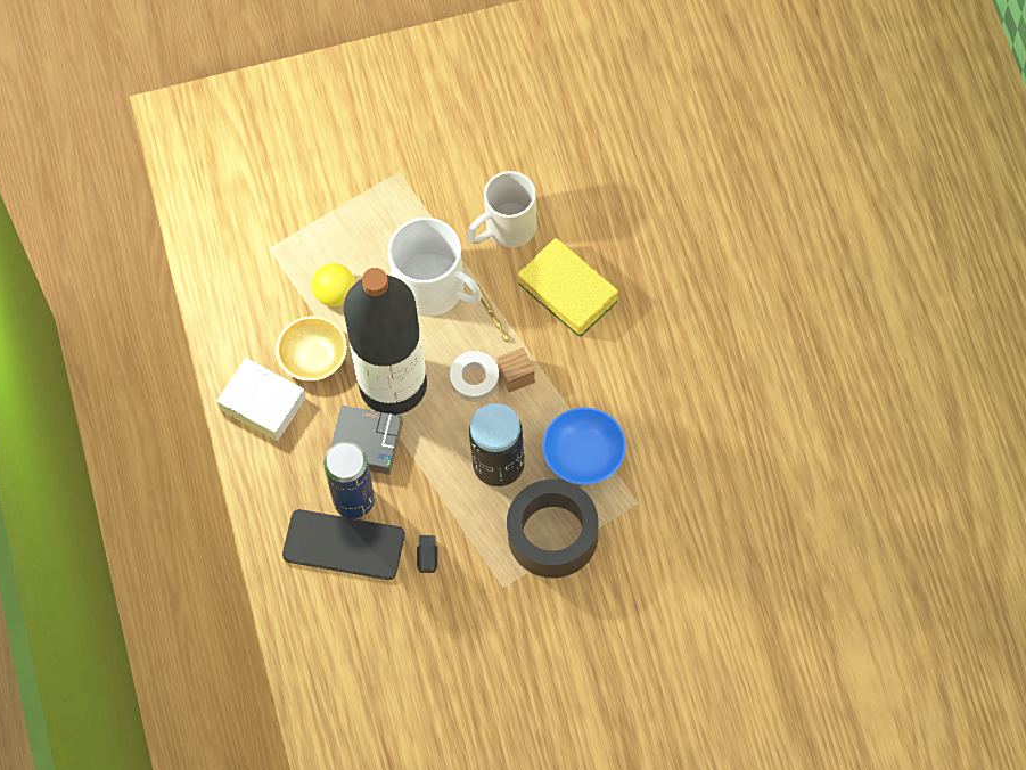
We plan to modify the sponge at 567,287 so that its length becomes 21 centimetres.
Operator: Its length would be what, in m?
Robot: 0.12 meters.
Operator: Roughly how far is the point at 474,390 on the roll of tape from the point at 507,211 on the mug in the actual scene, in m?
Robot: 0.26 meters.
